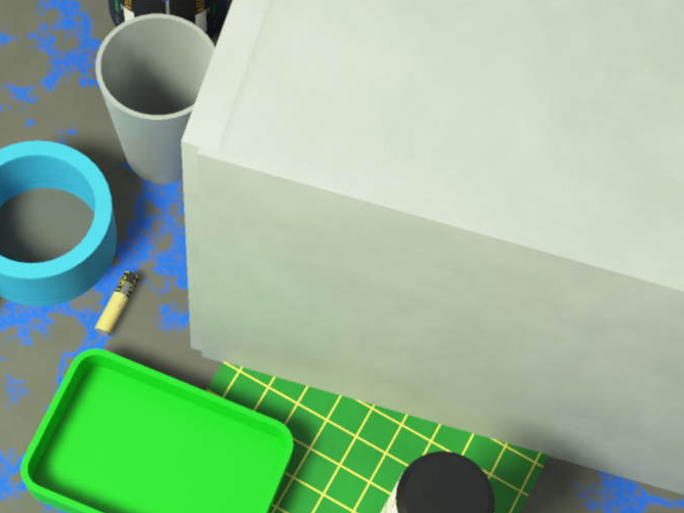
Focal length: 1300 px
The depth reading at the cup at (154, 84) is 873 mm.
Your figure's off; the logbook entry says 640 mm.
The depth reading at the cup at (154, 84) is 640 mm.
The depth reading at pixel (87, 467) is 590 mm.
